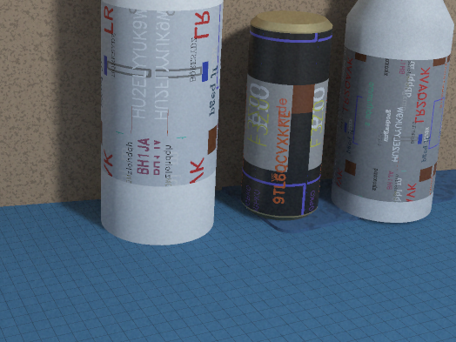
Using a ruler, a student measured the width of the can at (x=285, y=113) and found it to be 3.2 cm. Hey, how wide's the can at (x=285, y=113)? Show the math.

Physical size: about 3.2 cm (from the question)
So the width is 3.2 cm.
